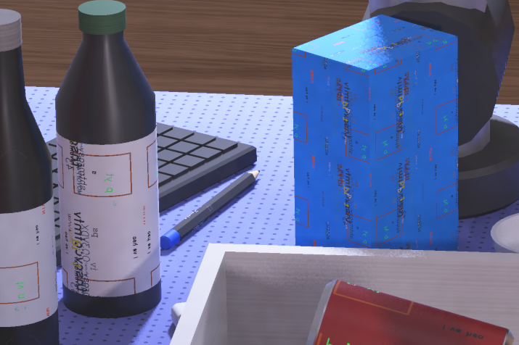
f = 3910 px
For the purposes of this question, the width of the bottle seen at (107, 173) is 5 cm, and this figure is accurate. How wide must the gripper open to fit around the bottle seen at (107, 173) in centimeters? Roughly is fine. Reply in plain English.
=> The true width of the bottle seen at (107, 173) is 5 cm.
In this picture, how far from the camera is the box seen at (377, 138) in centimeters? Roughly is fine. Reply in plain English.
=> The scene depth at the box seen at (377, 138) is 200 cm.
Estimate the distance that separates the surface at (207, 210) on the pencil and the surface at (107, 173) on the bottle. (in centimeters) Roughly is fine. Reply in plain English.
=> Measured point to point, the surface at (207, 210) on the pencil and the surface at (107, 173) on the bottle are 15 cm apart.
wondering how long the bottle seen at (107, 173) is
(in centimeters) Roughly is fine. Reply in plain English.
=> The longest visible dimension of the bottle seen at (107, 173) is 16 cm.
